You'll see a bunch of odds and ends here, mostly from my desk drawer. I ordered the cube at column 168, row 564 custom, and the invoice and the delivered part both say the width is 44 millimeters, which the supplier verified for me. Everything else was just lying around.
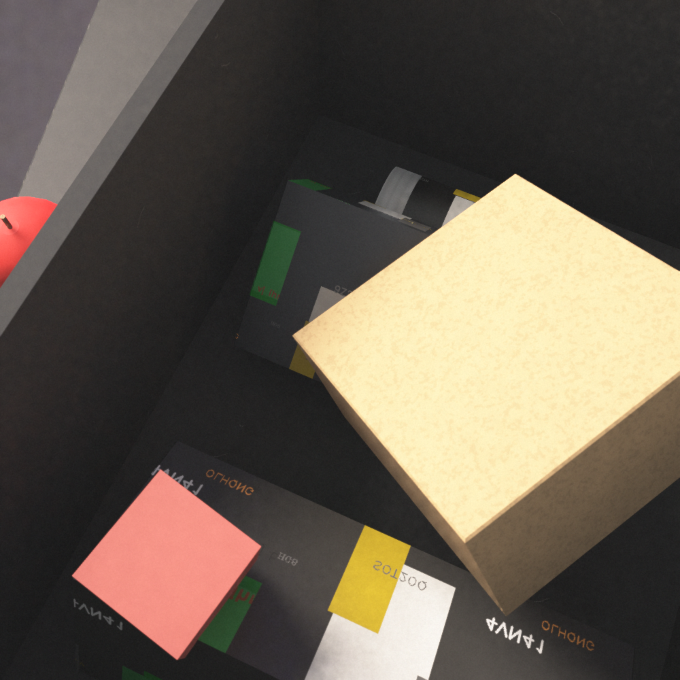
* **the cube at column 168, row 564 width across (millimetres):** 44
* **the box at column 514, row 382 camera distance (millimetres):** 260
